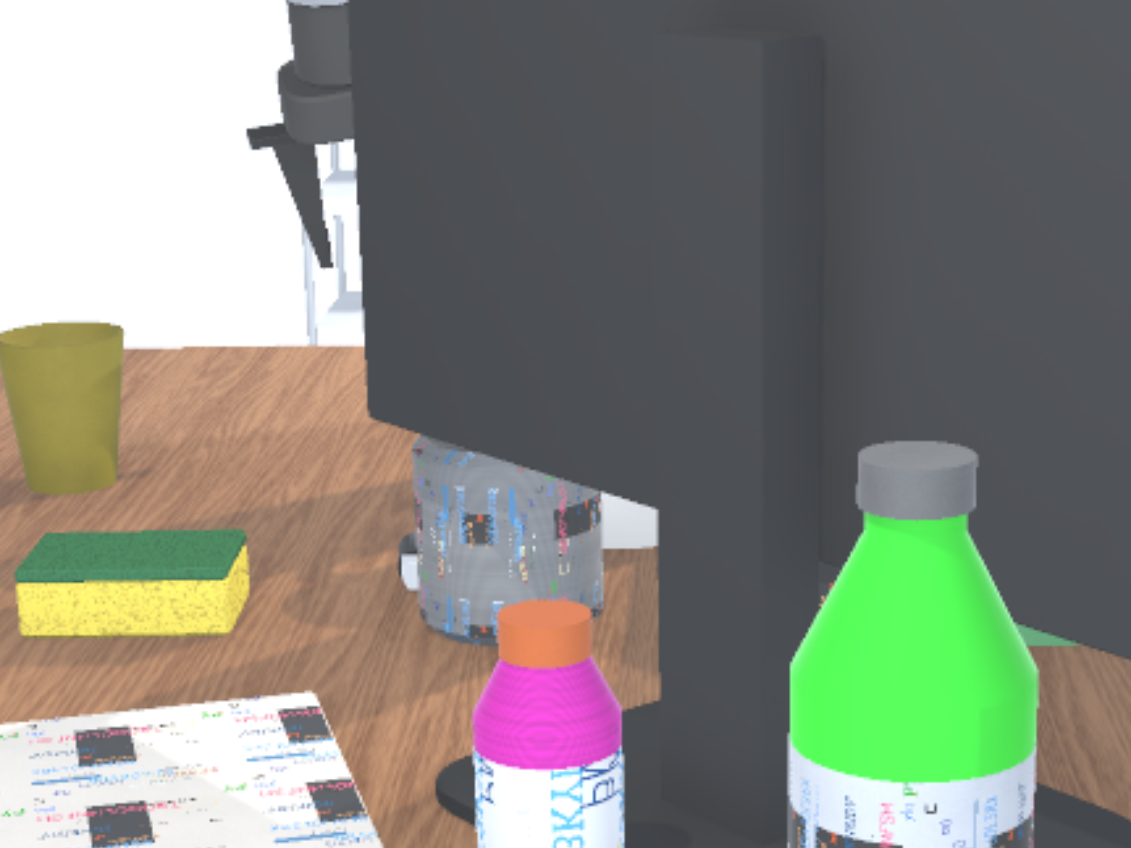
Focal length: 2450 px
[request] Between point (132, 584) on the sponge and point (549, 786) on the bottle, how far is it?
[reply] 15.1 inches
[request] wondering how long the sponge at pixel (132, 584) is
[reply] 4.1 inches
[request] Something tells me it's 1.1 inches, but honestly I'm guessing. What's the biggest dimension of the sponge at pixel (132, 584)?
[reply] 4.1 inches
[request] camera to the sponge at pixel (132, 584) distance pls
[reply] 43.4 inches
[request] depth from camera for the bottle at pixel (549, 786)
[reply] 30.3 inches
